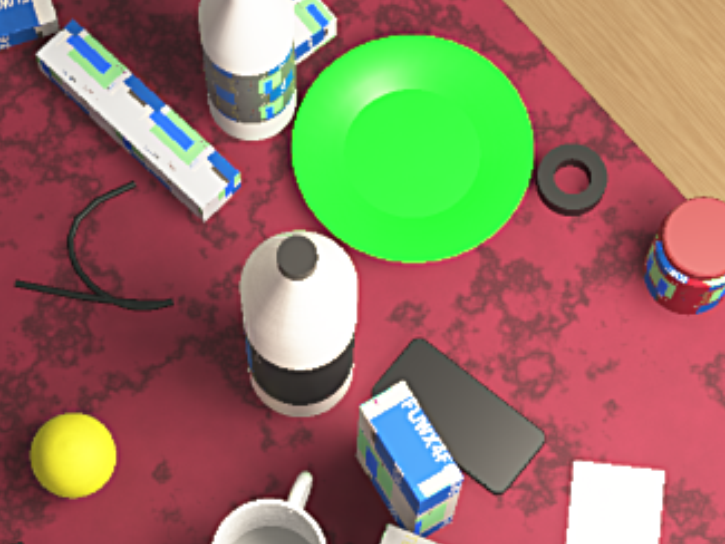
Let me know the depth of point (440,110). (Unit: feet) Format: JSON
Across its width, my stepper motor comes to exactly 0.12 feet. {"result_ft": 6.9}
